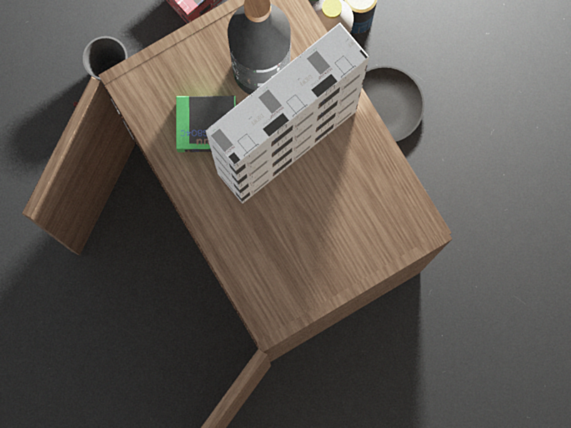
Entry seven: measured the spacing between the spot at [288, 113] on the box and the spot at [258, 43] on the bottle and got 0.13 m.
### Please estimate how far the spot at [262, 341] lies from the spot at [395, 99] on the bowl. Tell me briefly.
0.66 m

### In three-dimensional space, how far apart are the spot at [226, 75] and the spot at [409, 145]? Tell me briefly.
0.54 m

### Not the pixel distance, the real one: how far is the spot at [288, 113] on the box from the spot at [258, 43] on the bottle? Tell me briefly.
Straight line: 0.13 m.

